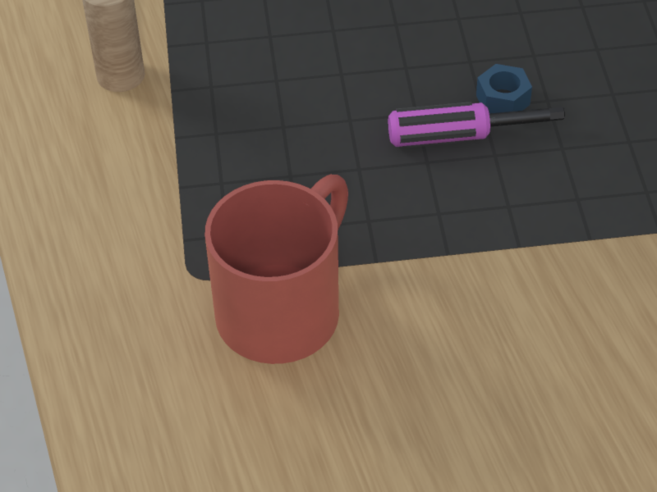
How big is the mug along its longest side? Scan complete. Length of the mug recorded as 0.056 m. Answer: It's 0.056 m long.
